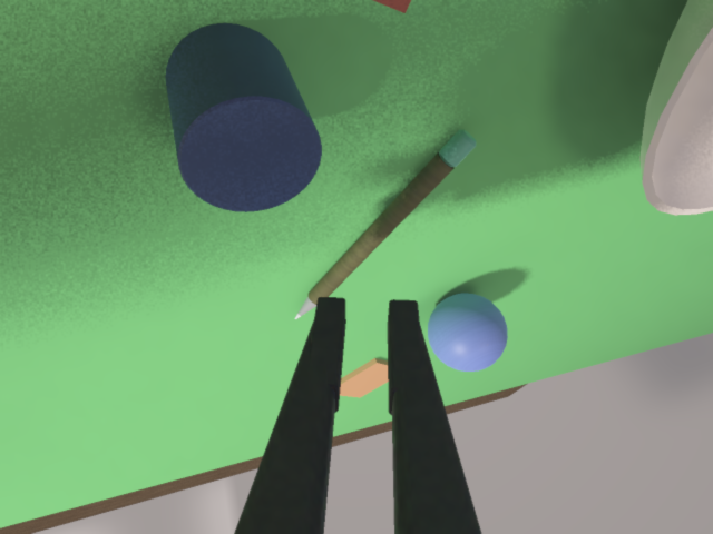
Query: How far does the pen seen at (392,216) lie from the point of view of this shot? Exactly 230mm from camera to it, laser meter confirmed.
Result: 230mm.
